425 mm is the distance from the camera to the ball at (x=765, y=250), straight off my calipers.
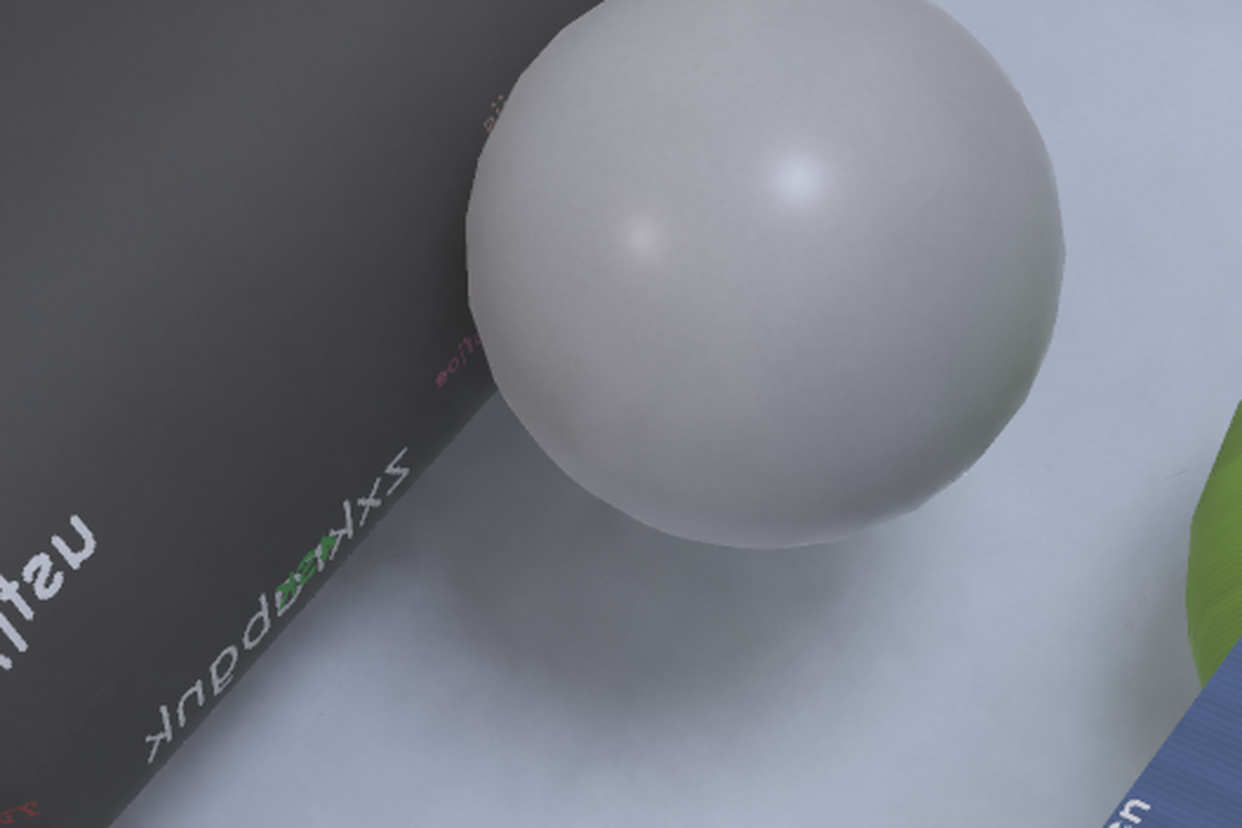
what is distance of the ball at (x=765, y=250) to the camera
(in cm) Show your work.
Distance: about 42.5 cm, as given
So the depth is 42.5 cm.
